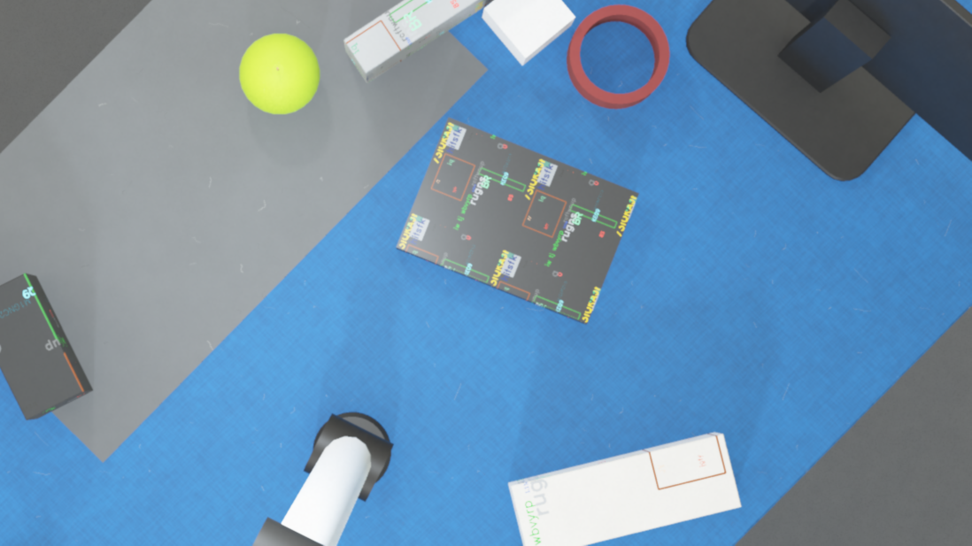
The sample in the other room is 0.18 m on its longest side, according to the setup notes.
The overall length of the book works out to 0.2 m.
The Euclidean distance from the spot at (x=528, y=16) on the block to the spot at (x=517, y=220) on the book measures 0.19 m.
